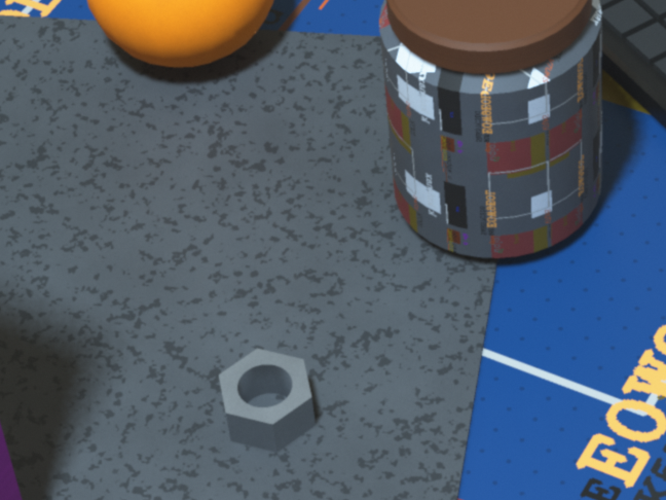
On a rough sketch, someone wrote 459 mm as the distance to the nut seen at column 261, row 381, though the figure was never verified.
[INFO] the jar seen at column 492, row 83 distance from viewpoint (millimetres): 904
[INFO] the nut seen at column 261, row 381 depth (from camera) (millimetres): 935
